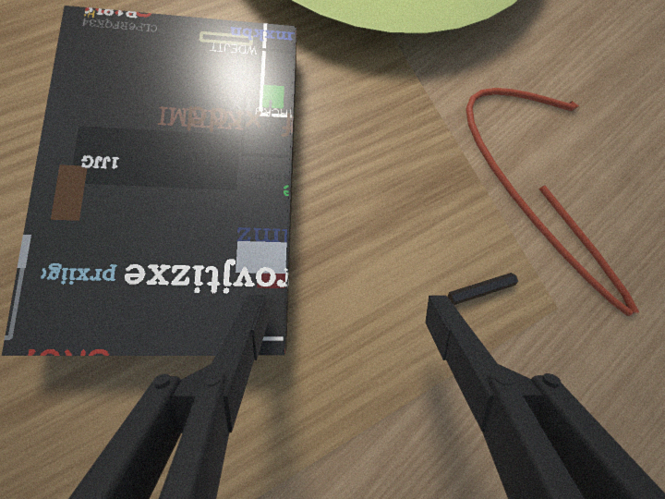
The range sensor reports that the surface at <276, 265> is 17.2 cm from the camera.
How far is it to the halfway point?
8.6 cm

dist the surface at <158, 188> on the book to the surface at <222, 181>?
3.2 cm

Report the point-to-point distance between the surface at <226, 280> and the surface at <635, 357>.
25.2 cm

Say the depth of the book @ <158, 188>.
17.3 cm

